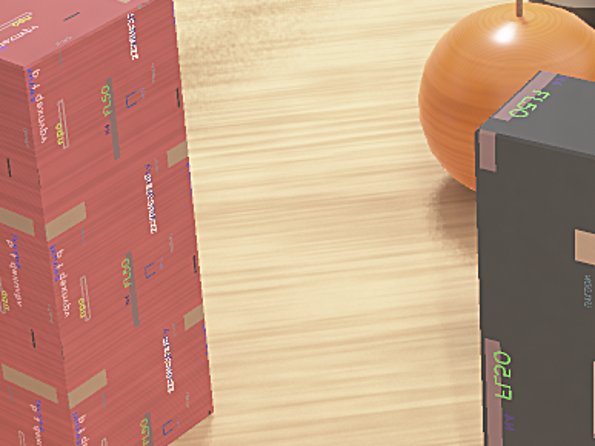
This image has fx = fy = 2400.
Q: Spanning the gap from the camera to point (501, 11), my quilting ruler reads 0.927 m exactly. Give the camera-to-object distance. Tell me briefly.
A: No need to estimate: it's 0.927 m.
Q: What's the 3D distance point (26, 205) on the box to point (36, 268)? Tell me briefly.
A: It comes to 0.023 m.
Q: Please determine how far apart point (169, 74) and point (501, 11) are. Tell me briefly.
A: Straight line: 0.205 m.
